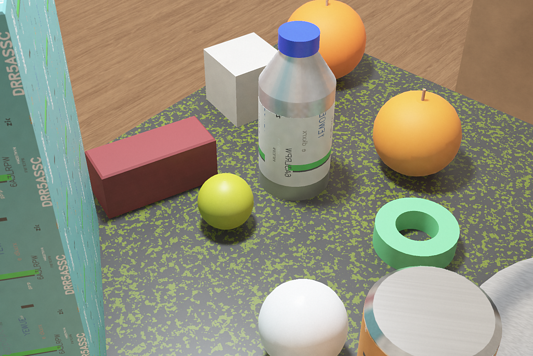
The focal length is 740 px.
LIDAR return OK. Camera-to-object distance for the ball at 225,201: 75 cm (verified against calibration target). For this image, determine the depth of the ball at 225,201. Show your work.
Distance = 75.0 cm (given)
So the depth is 75.0 cm.
